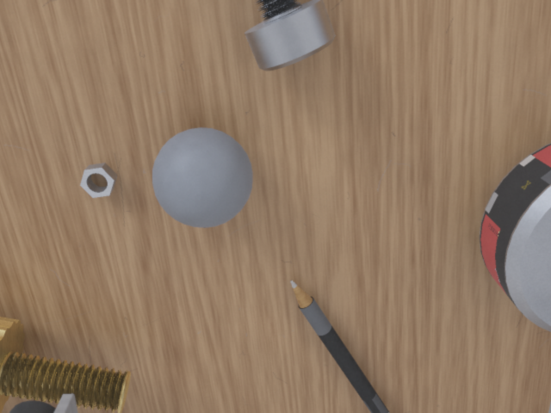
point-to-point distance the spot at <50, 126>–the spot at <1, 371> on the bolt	111 millimetres.
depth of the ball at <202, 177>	188 millimetres.
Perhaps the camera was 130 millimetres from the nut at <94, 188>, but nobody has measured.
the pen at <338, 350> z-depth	258 millimetres.
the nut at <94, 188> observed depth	225 millimetres.
